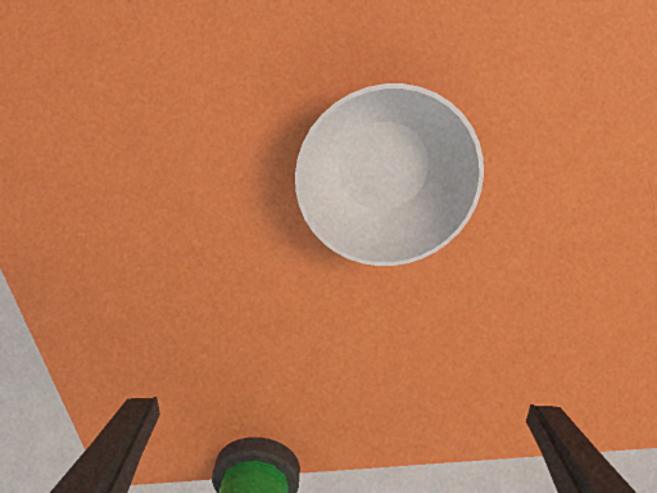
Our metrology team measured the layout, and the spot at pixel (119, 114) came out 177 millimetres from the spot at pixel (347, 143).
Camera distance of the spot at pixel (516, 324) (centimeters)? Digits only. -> 43.2
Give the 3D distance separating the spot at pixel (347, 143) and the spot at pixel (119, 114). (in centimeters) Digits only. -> 17.7
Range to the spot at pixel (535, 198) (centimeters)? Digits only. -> 38
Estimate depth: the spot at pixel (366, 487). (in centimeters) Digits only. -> 169.5
